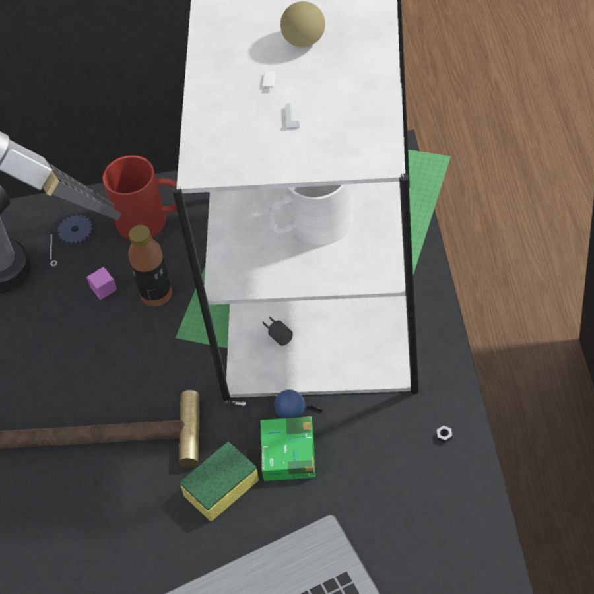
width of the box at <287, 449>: 7 centimetres
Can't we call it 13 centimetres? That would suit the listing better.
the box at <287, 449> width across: 7 centimetres
